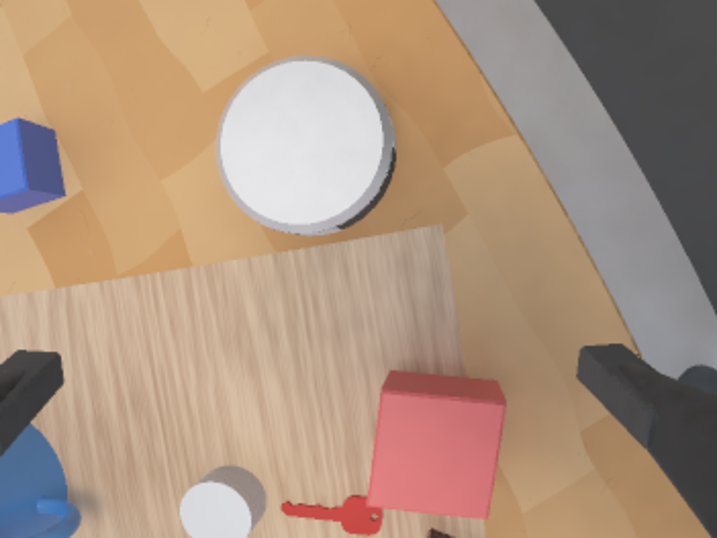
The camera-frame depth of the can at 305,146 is 29.8 cm.
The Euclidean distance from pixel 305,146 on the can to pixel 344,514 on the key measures 18.7 cm.
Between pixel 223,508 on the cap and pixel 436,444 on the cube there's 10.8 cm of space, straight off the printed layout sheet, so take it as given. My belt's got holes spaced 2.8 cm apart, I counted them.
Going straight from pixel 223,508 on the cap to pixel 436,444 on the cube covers 10.8 cm.
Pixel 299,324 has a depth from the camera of 31.8 cm.
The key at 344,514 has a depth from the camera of 31.2 cm.
